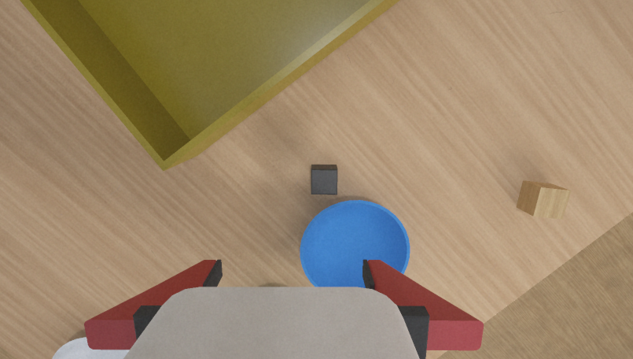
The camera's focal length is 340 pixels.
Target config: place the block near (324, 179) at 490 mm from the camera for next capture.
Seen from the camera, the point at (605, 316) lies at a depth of 1170 mm.
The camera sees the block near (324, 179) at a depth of 316 mm.
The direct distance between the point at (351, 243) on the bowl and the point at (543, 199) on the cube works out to 184 mm.
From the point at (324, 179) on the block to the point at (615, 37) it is 293 mm.
